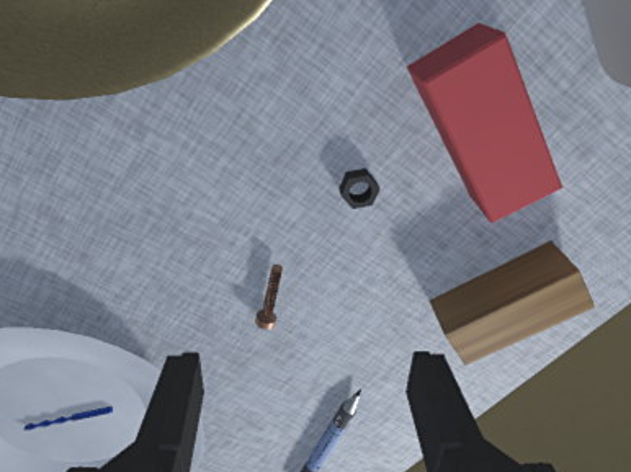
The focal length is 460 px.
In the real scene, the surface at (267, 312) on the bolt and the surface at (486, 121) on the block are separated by 0.143 m, point to point.
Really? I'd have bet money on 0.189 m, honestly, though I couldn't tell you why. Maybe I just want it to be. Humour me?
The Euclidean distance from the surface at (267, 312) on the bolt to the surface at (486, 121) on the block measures 0.143 m.
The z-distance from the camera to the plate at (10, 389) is 0.273 m.
